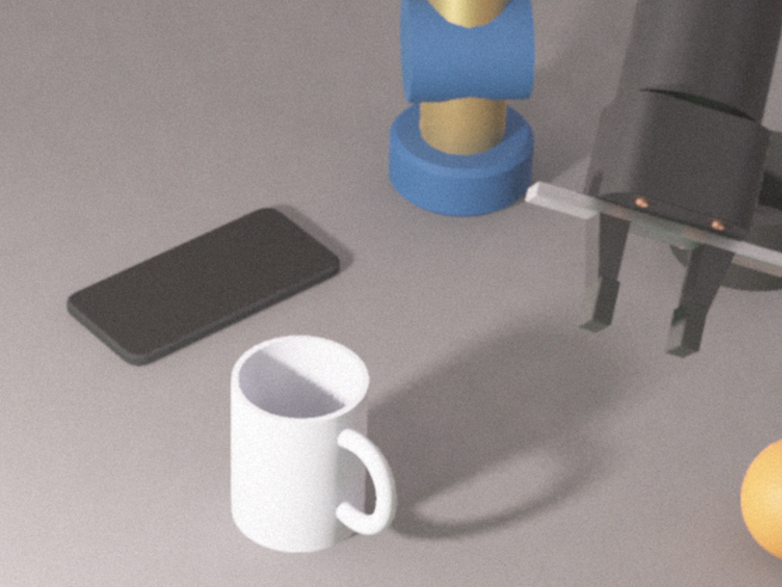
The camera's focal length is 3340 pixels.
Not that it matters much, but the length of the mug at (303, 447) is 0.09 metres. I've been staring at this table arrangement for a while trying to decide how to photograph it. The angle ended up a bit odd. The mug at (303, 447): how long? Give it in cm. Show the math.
Physical size ≈ 9.0 cm (your figure)
So the length is 9.0 cm.
